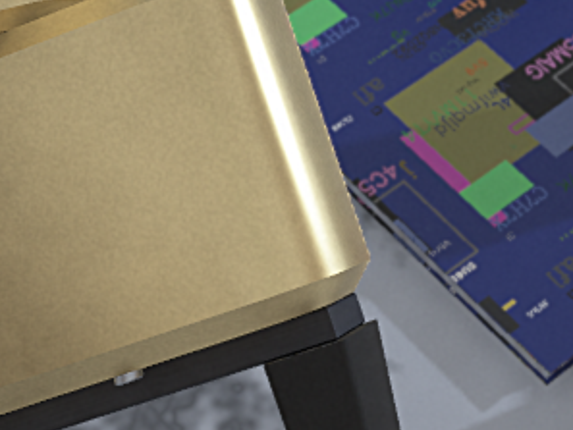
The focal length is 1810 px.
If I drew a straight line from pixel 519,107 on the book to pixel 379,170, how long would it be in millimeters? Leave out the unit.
67
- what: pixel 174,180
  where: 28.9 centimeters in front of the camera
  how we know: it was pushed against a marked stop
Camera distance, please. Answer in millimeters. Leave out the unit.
289
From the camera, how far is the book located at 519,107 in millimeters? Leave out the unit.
751
